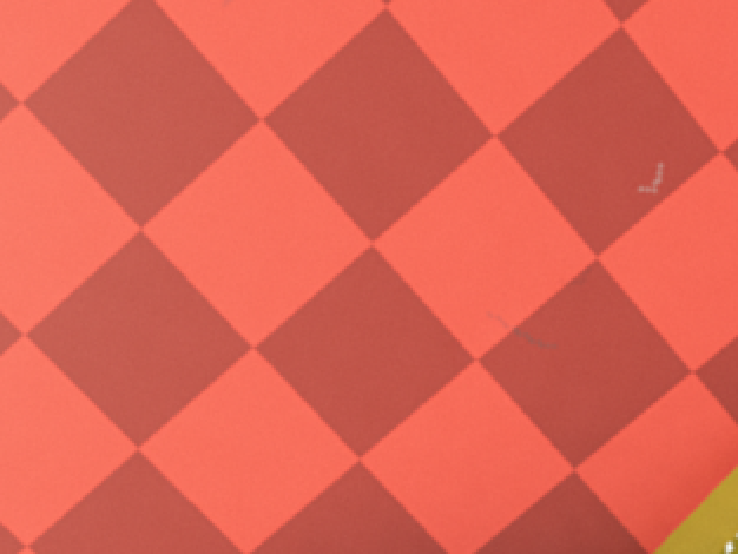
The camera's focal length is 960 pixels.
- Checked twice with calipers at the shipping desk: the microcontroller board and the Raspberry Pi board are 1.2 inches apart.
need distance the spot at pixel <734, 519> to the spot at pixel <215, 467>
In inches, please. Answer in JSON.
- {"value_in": 2.2}
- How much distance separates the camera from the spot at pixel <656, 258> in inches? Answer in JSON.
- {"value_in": 4}
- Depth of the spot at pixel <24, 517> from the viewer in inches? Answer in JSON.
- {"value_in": 4.3}
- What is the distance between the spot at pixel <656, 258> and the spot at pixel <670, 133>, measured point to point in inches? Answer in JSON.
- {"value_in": 0.5}
